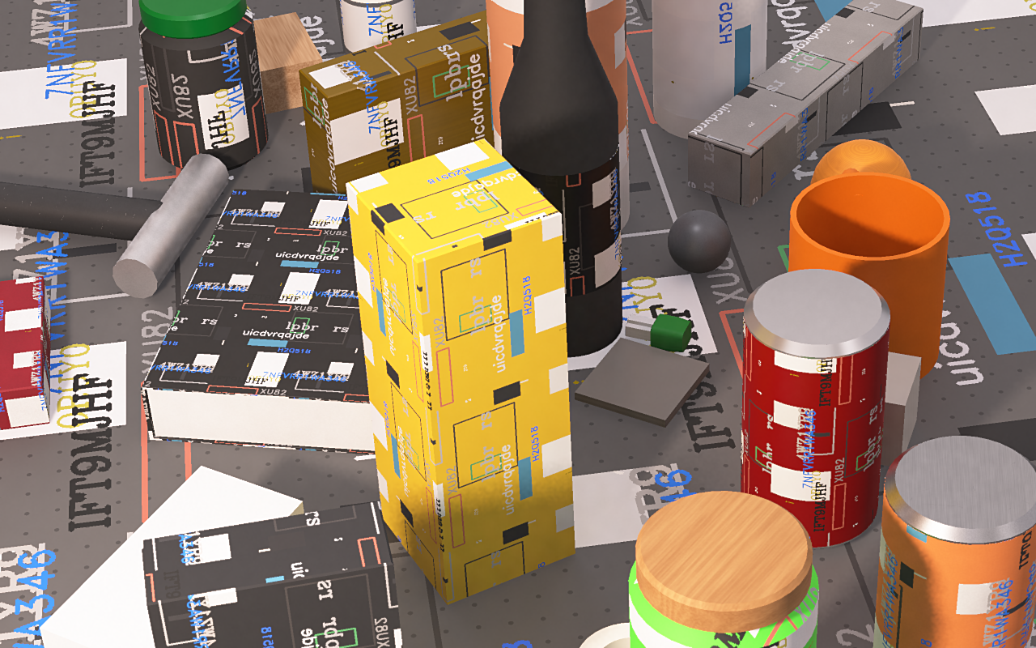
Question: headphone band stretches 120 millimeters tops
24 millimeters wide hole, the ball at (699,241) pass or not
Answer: No.

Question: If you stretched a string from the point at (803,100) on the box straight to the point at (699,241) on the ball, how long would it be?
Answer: 146 millimeters.

